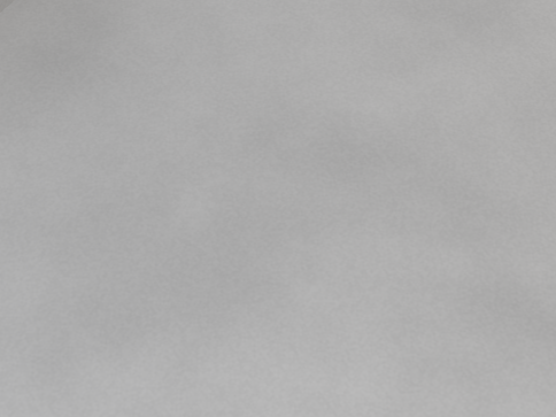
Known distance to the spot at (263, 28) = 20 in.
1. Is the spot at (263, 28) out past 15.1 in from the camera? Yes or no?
yes
